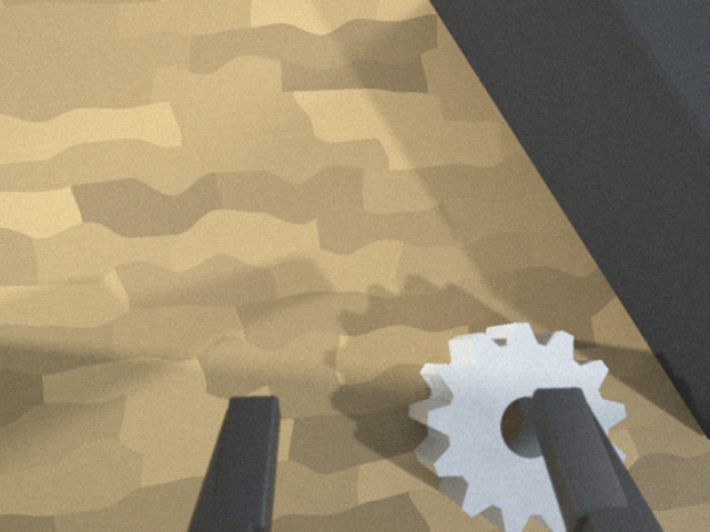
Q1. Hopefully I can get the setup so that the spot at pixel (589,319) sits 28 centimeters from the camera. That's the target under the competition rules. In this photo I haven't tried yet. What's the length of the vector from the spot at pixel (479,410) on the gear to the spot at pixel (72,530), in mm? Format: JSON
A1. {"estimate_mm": 91}

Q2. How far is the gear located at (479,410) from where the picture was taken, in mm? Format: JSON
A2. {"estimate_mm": 123}

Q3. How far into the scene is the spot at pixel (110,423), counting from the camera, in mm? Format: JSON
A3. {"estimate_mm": 132}

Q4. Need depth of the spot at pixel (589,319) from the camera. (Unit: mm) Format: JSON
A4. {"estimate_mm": 149}

